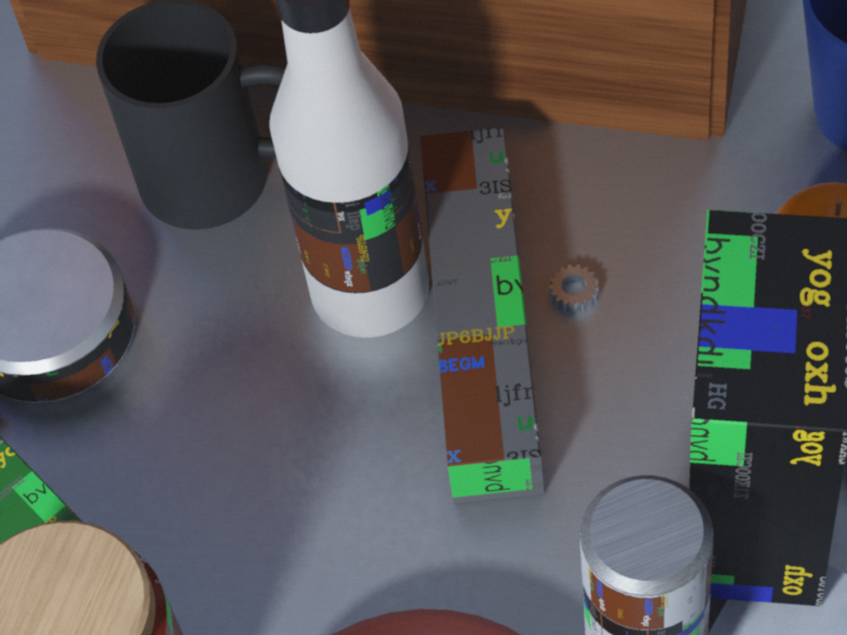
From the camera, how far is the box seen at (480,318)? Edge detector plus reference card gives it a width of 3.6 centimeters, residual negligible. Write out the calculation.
Physical size = 3.6 cm (from the question)
Opposite edges: (436, 320), (524, 311)
Size in pixels = √((524 - 436)² + (320 - 311)²) = 88 px
Focal length ≈ 2120 px
Distance = focal length × physical size / size in pixels = 2120 × 3.6 / 88 = 86.7 cm
